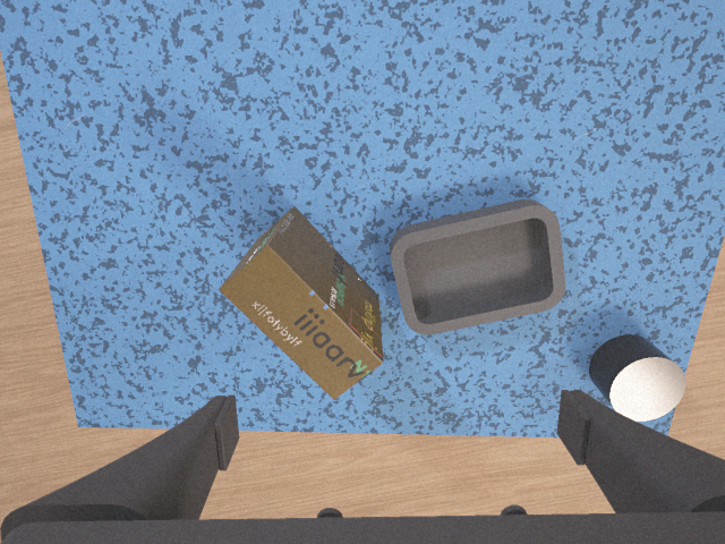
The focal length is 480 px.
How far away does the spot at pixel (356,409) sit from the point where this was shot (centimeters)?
36.6 centimeters

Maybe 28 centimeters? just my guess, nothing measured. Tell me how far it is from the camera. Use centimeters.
36.6 centimeters

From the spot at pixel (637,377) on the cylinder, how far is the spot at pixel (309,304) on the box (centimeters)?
23 centimeters

